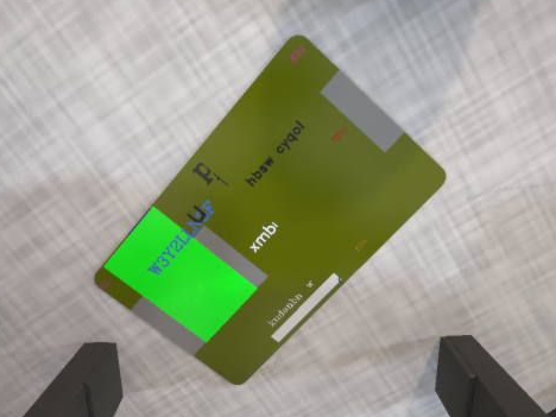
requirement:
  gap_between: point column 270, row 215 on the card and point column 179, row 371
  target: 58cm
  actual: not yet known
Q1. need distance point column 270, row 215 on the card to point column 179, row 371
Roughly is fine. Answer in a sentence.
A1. Measured point to point, point column 270, row 215 on the card and point column 179, row 371 are 6cm apart.

